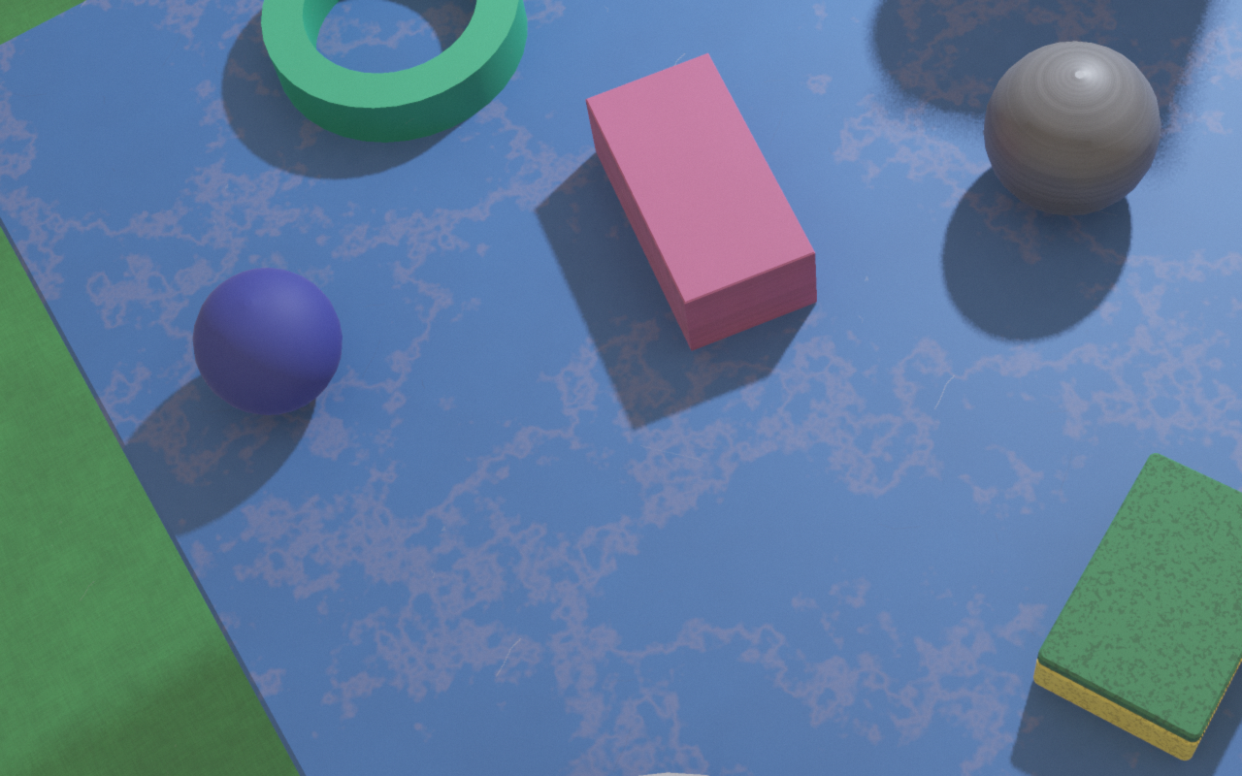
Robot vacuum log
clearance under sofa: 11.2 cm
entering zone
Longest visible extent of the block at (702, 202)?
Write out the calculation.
Depth ≈ 77.5 cm
Edges: (645, 77), (762, 322)
Size in the image = √((762 − 645)² + (322 − 77)²) = 272 px
Focal length ≈ 1960 px
Physical size = depth × size in the image ÷ focal length = 77.5 × 272 ÷ 1960 = 10.8 cm
